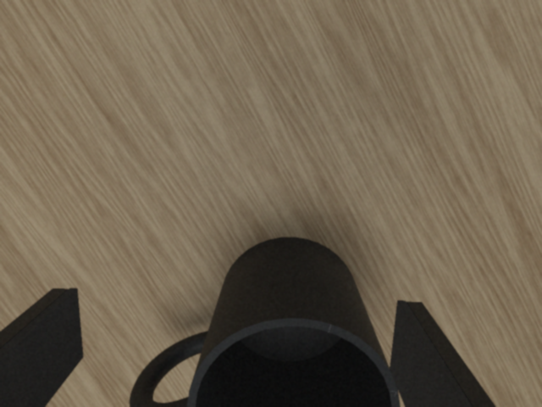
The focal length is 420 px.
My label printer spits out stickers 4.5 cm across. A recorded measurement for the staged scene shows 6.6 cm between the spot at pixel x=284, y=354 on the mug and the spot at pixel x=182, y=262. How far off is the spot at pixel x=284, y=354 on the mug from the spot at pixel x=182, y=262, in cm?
6.6 cm

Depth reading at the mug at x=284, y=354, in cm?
20.1 cm

